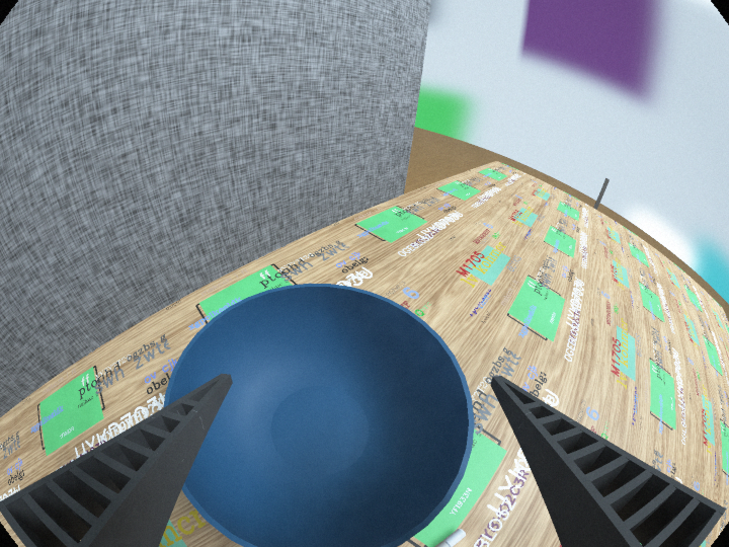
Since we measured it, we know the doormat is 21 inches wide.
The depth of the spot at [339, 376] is 7.1 inches.
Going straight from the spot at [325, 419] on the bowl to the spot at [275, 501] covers 2.5 inches.
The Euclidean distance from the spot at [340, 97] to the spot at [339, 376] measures 26.6 inches.
